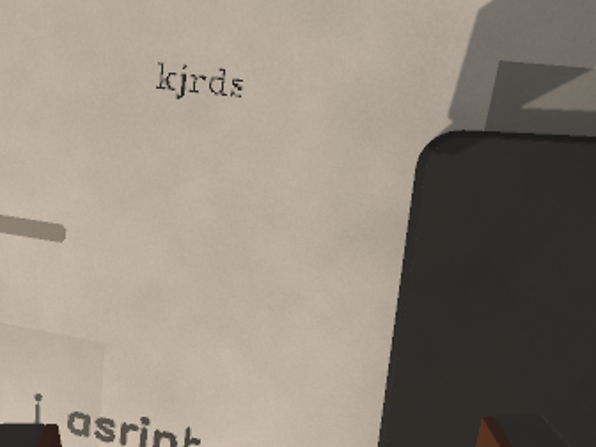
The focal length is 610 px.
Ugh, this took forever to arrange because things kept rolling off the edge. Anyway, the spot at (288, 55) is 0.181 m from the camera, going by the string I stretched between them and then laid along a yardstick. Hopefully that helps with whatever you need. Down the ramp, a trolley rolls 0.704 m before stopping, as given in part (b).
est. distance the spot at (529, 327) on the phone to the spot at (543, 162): 0.044 m
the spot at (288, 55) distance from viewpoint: 0.181 m
